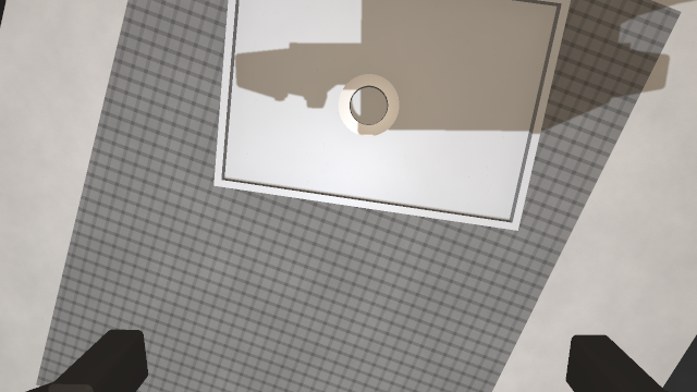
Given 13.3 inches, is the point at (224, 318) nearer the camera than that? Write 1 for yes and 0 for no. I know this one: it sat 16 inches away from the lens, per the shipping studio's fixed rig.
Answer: 0
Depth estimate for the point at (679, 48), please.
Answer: Depth: 13.4 inches.
